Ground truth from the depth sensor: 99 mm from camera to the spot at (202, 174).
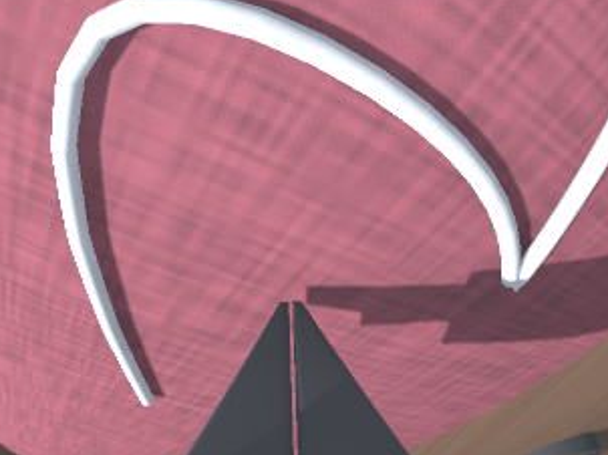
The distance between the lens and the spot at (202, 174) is 99 mm.
